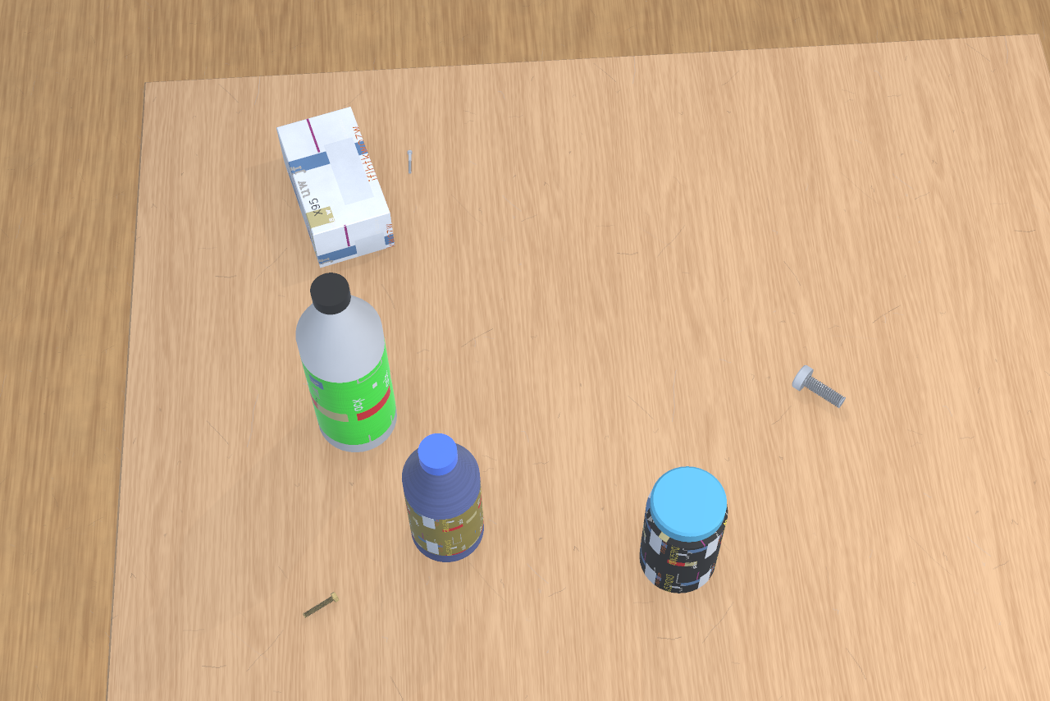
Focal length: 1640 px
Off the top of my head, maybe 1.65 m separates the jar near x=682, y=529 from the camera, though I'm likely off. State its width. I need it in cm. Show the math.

Depth ≈ 128.1 cm
Edge pixels: (643, 520), (721, 539)
Apparent size = sqrt((721 - 643)^2 + (539 - 520)^2) = 80 px
Physical size = depth * apparent size / focal length = 128.1 * 80 / 1640 = 6.2 cm
